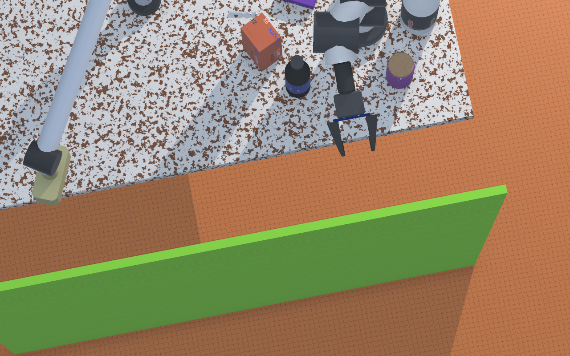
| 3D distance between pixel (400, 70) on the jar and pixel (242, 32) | 0.38 m |
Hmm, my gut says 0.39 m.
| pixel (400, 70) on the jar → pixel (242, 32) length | 0.38 m |
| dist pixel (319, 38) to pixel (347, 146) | 1.04 m |
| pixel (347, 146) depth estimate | 5.81 m |
